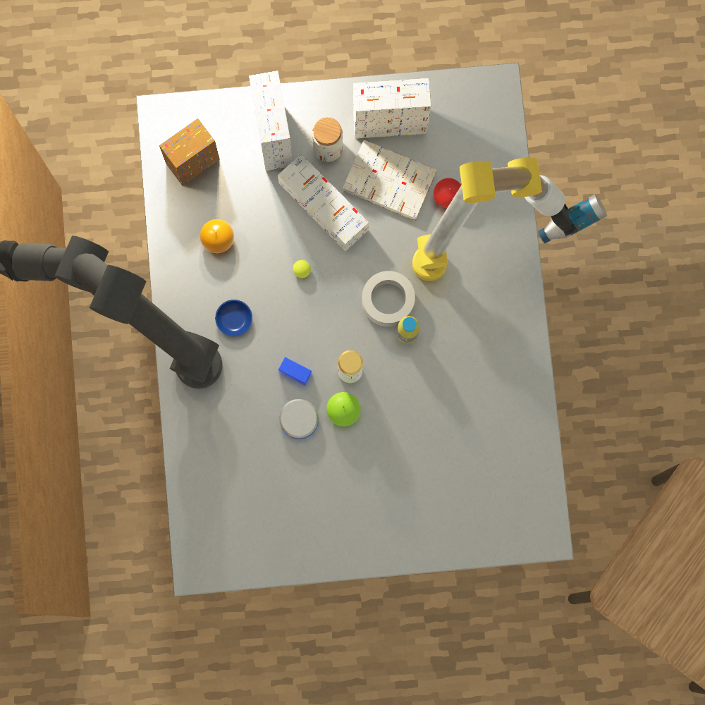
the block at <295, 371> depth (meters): 3.9
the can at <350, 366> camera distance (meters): 3.8
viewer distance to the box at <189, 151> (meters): 3.8
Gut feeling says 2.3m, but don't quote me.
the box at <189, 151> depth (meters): 3.8
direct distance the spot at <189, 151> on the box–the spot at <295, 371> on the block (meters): 0.5
